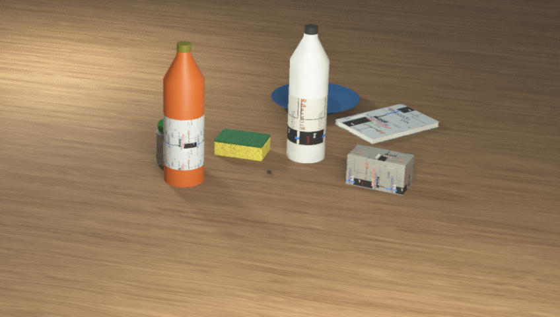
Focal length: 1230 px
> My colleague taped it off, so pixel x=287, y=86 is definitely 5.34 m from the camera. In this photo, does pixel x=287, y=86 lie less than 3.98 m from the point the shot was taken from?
no
